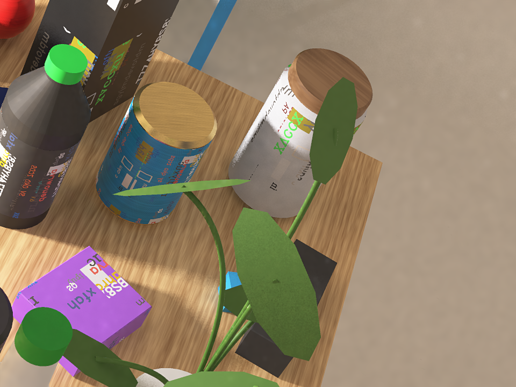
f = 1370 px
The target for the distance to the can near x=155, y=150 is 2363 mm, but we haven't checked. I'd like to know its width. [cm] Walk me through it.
Distance ≈ 114.6 cm
Edge pixels: (117, 132), (193, 174)
Size in pixels = √((193 − 117)² + (174 − 132)²) = 87 px
Actual size = distance × size in pixels ÷ focal length = 114.6 × 87 ÷ 1370 = 7.3 cm
